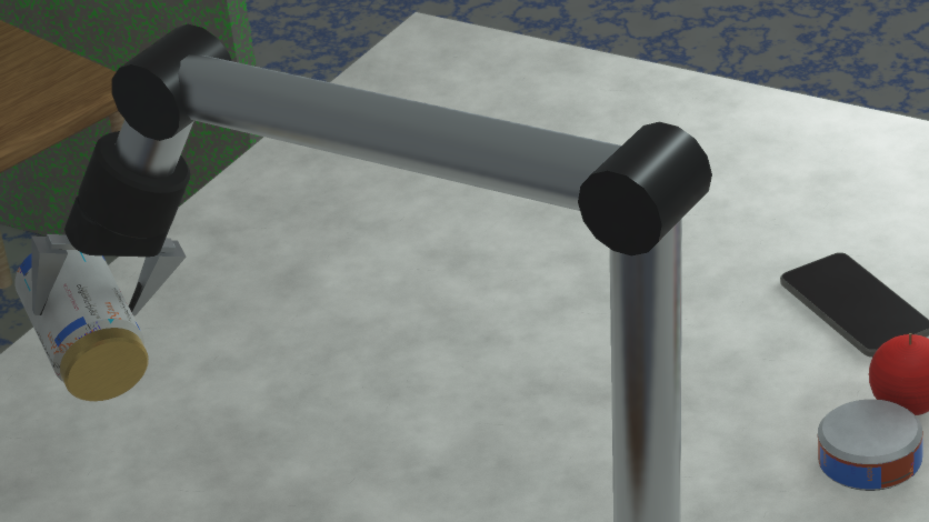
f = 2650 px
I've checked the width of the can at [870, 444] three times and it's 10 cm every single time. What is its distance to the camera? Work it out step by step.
Actual span = 10.0 cm (as stated)
Edges: (818, 444), (921, 444)
Span in the image = 921 - 818 = 103 px
Depth = focal length * actual span / span in the image = 2650 * 10.0 / 103 = 257.3 cm
